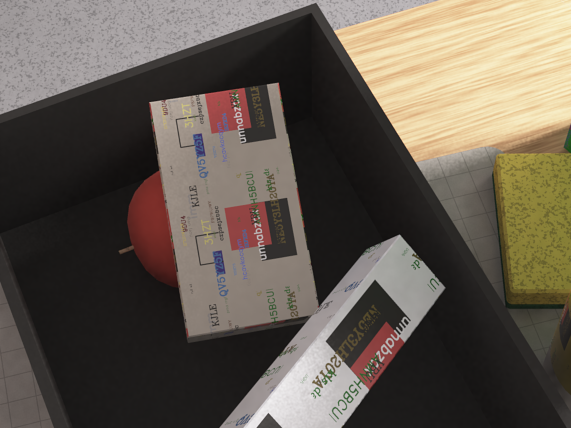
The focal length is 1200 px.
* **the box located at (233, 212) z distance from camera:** 27.8 in.
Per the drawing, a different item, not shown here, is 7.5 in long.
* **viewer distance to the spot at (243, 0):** 77.6 in.
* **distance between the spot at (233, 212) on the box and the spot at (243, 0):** 51.8 in.
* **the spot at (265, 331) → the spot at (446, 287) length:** 5.2 in.
